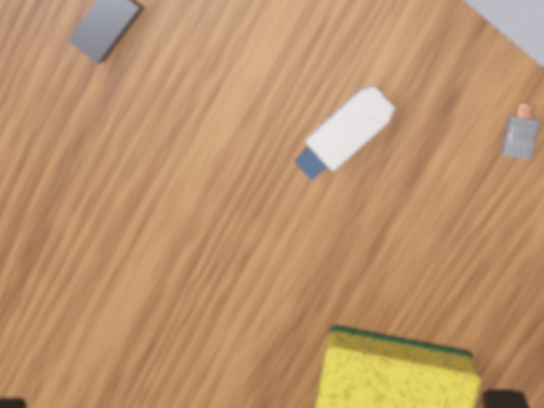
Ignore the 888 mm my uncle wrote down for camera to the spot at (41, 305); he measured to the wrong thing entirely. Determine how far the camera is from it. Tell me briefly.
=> 369 mm or so.
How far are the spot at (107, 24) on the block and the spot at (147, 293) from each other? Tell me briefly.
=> Around 138 mm.
